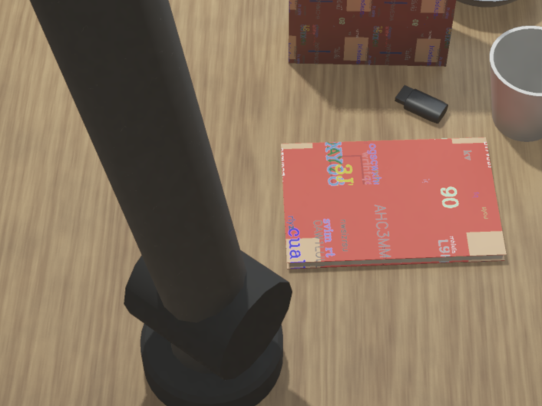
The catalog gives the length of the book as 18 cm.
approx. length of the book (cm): 18
